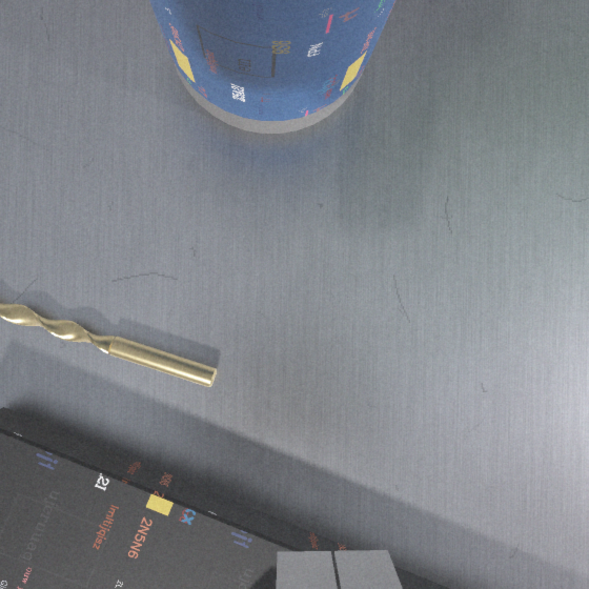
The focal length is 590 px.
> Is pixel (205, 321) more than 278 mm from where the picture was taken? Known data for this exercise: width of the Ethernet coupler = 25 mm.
no
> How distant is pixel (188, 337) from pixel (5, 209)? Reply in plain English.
Looks like 75 mm.
